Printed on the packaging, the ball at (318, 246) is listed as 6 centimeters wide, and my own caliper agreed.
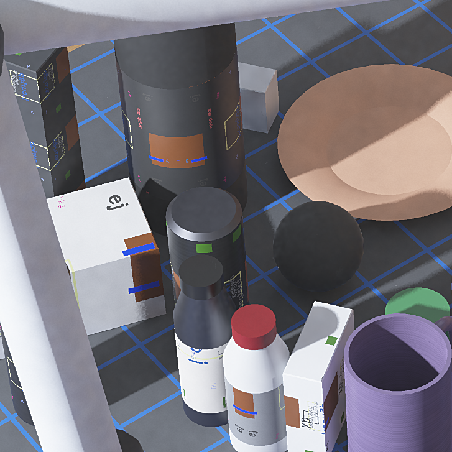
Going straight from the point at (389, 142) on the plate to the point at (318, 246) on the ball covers 16 centimeters.
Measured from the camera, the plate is 197 centimeters away.
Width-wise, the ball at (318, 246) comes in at 6 centimeters.
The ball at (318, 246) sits 184 centimeters from the camera.
